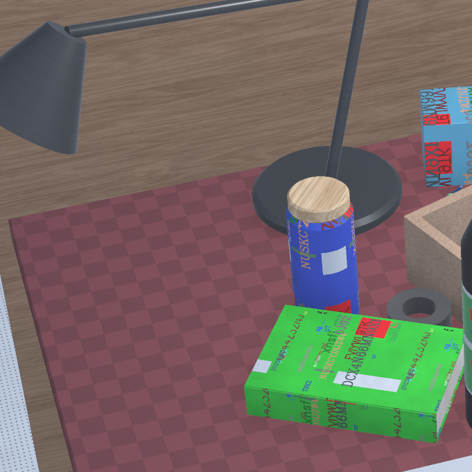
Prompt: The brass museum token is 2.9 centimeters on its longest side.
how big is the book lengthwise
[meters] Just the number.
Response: 0.18

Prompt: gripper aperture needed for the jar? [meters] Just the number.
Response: 0.06

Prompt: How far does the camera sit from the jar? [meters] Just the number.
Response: 1.83

